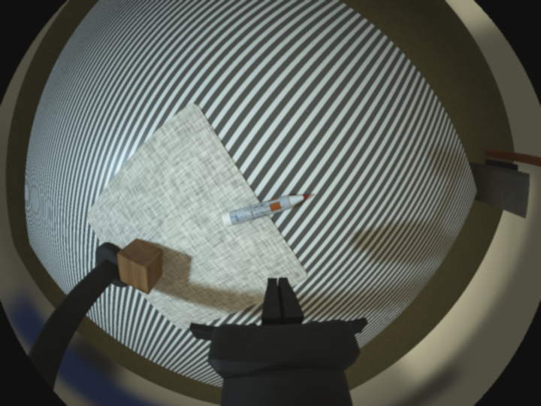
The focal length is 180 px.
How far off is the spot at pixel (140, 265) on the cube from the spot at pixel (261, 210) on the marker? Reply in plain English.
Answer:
7 inches
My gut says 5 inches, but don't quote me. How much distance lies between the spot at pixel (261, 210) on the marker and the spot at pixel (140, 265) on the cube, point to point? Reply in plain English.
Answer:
7 inches
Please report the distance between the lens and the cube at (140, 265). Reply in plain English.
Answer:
7 inches from the camera.
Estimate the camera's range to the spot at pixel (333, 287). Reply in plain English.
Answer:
Roughly 11 inches.
